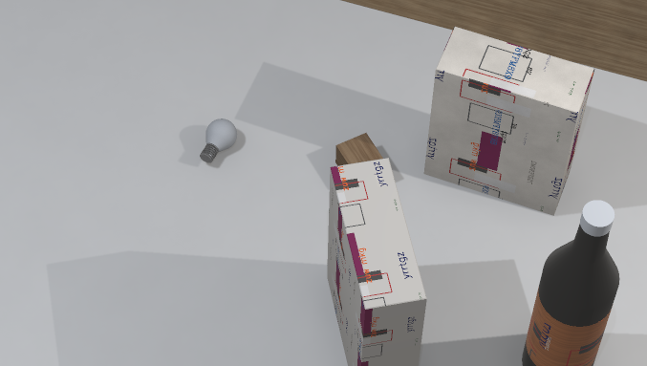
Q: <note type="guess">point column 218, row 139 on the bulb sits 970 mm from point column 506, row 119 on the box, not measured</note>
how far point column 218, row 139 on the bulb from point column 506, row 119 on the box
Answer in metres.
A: around 0.35 m
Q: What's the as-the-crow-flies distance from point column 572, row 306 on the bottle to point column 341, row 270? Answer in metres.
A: around 0.24 m
